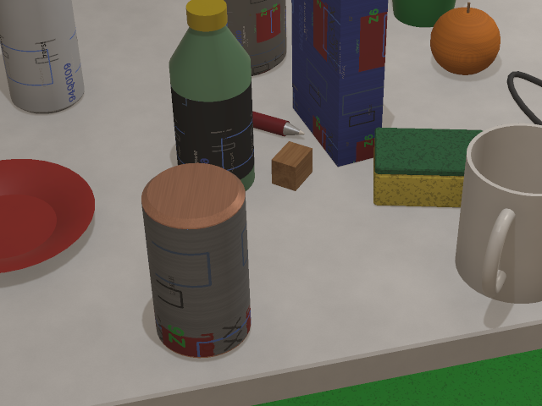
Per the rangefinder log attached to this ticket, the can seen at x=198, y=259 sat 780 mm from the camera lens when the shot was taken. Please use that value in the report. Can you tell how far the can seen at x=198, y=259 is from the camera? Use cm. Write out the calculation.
Distance from the camera ≈ 78.0 cm (given)
Answer: 78.0 cm
